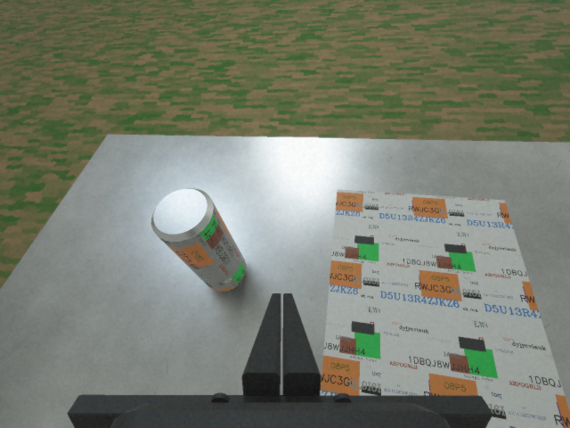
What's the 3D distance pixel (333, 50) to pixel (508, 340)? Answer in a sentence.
I get 77.4 inches.

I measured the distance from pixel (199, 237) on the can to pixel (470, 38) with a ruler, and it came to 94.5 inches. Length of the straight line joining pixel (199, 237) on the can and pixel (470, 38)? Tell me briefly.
According to the information above, 94.5 inches.

